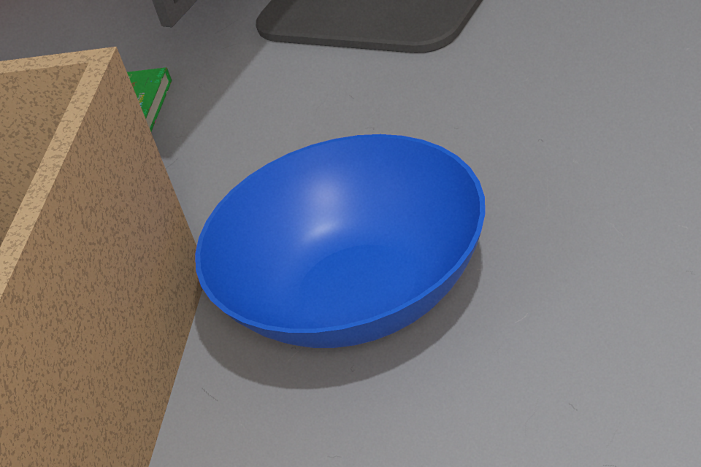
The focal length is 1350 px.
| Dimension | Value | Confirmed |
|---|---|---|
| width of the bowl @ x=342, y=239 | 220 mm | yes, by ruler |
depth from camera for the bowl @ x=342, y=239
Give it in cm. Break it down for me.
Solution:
Physical size ≈ 22.0 cm (as stated)
Edges: (203, 289), (483, 195)
Size in the image = √((483 - 203)² + (289 - 195)²) = 295 px
Depth = focal length · physical size / size in the image = 1350 · 22.0 / 295 = 100.7 cm
